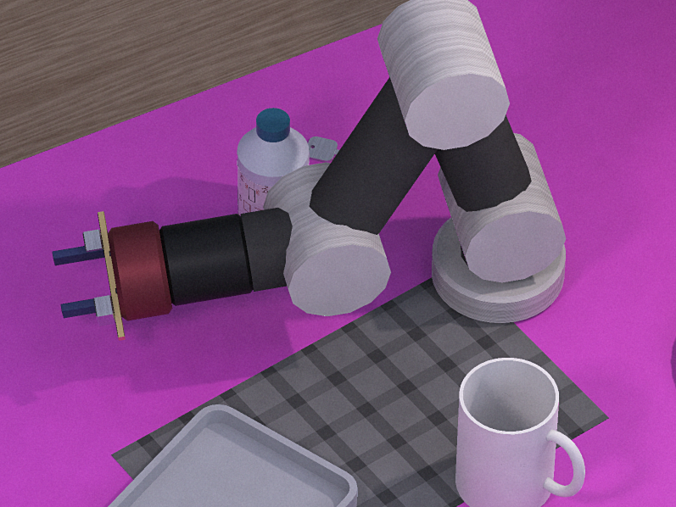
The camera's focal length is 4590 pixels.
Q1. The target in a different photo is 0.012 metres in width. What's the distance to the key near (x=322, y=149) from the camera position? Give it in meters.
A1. 4.21 metres

